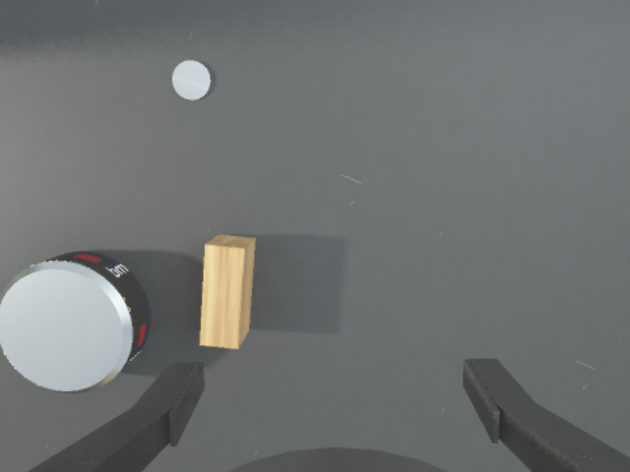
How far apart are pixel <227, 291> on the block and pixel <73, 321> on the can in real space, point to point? The distance from pixel <227, 291> on the block to pixel <73, 321> on the can is 95 mm.
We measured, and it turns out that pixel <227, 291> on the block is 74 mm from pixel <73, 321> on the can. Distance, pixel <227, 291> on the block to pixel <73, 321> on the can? Going straight from pixel <227, 291> on the block to pixel <73, 321> on the can covers 74 mm.
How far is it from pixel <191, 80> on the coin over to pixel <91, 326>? Measured point to point, pixel <191, 80> on the coin and pixel <91, 326> are 125 mm apart.
